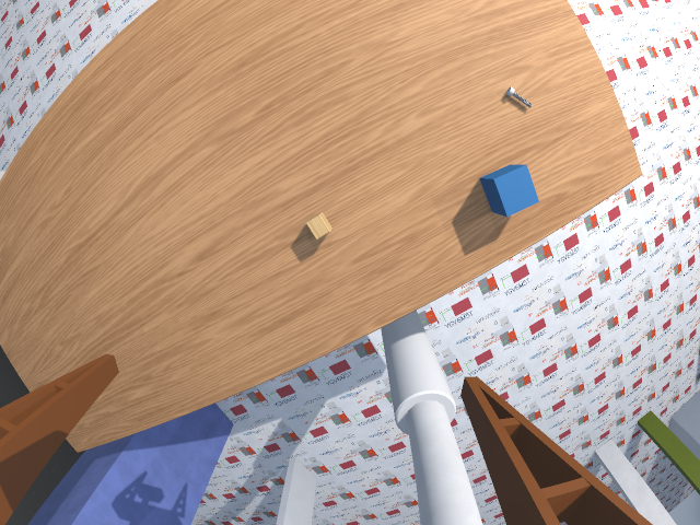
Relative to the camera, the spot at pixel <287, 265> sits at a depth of 406 millimeters.
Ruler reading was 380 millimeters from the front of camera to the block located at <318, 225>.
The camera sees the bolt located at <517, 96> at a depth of 353 millimeters.
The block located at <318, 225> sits 380 millimeters from the camera.
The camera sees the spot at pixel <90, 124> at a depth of 370 millimeters.
